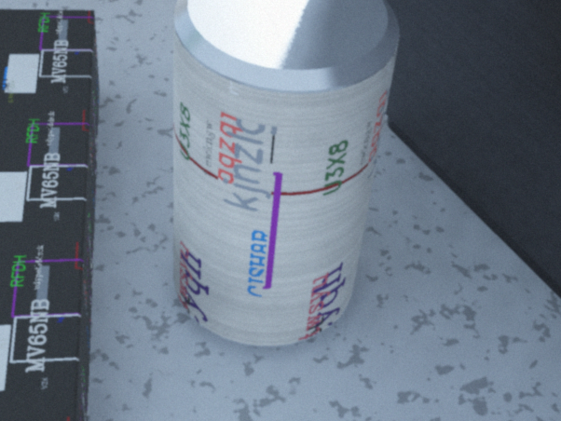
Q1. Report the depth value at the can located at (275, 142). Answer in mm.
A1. 292 millimeters

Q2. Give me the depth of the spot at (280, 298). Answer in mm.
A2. 341 millimeters

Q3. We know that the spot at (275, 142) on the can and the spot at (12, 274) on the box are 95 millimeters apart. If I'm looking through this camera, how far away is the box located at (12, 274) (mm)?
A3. 324 millimeters

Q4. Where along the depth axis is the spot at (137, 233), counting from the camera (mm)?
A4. 397 millimeters

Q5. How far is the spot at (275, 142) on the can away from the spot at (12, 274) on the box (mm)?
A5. 95 millimeters

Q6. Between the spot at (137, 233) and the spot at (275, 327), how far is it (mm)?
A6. 76 millimeters

